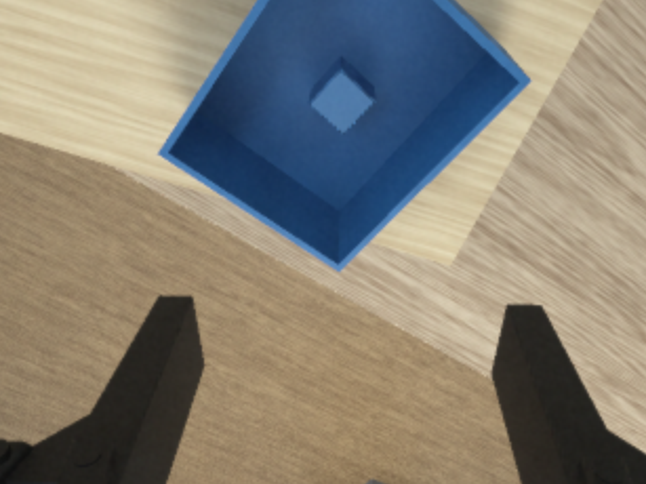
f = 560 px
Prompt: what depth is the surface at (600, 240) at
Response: 48.6 cm

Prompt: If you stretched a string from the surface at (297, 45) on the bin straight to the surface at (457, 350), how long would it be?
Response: 33.8 cm

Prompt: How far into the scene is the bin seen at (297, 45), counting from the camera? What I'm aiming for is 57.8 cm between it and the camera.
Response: 40.2 cm

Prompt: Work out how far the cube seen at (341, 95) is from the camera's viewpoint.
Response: 38.6 cm

